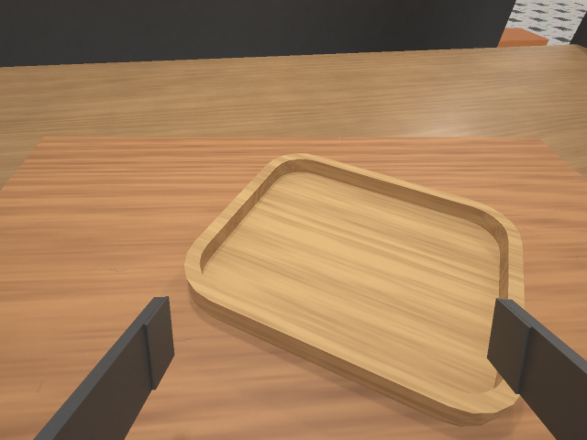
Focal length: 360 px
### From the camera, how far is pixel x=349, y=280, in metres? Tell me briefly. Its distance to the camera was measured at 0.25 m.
It's 0.25 m away.

